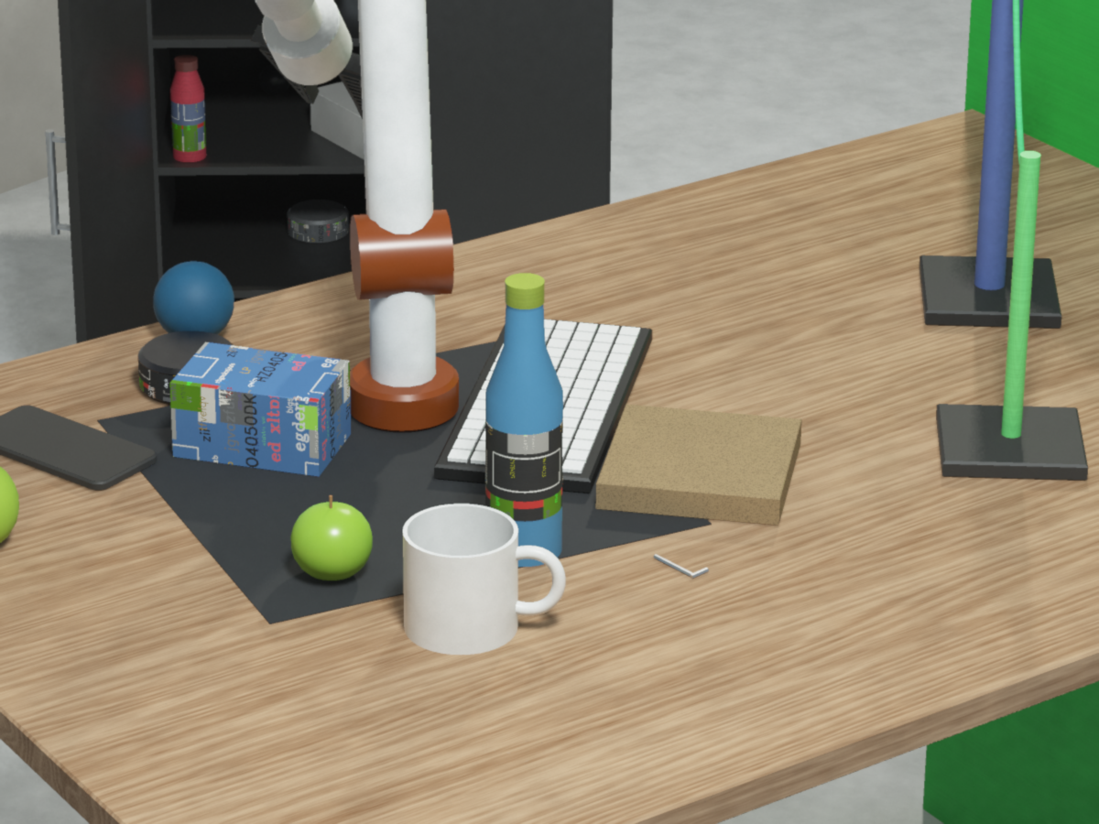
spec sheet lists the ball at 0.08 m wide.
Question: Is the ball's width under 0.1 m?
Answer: yes

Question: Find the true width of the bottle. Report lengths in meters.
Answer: roughly 0.07 m

